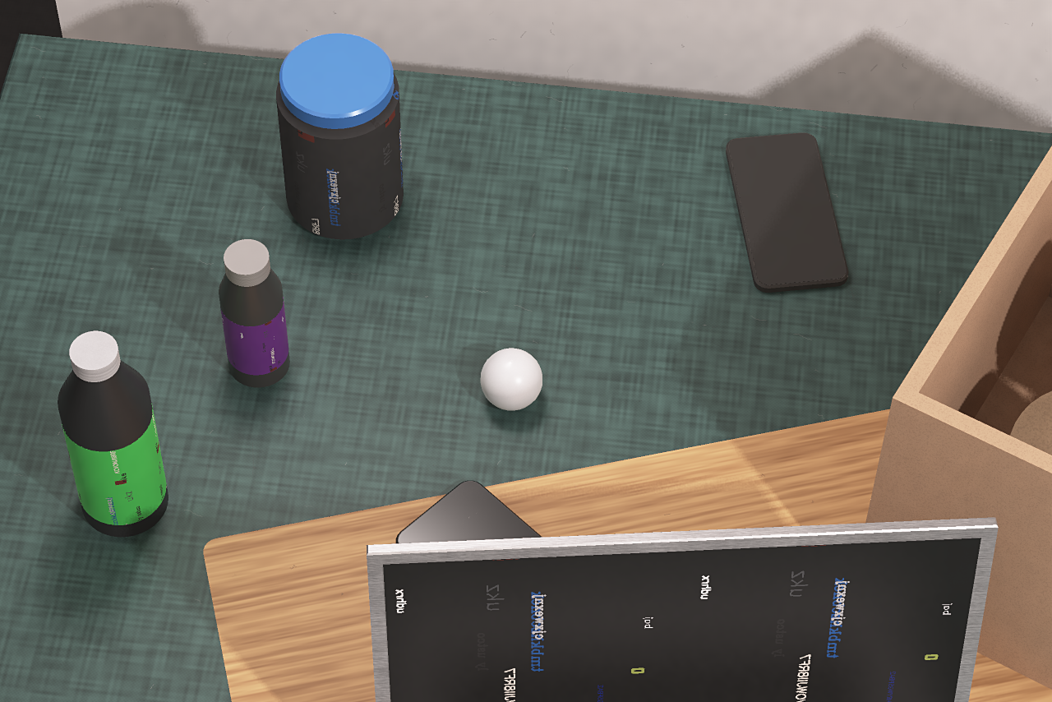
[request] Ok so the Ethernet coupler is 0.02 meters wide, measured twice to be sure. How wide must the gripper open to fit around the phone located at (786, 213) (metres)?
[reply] 0.07 meters
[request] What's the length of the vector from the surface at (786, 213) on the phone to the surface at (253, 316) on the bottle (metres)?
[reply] 0.41 meters
